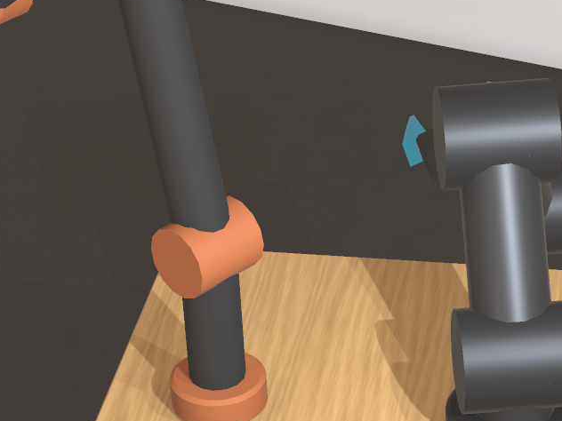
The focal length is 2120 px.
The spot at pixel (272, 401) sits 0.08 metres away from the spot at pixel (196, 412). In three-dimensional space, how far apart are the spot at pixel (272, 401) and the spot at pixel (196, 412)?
It comes to 0.08 metres.

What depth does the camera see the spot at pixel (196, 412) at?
That's 1.92 metres.

